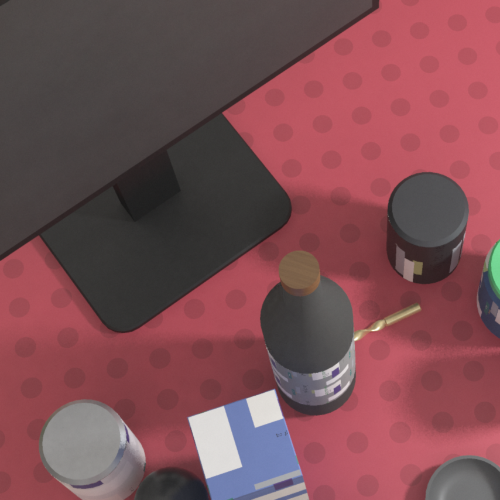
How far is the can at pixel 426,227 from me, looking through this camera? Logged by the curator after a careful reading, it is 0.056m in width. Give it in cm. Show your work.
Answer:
Real size = 5.6 cm (as stated)
Endpoints: (387, 226), (465, 229)
Apparent size = sqrt((465 - 387)^2 + (229 - 226)^2) = 78 px
Focal length ≈ 1290 px
Depth = focal length * real size / apparent size = 1290 * 5.6 / 78 = 92.6 cm
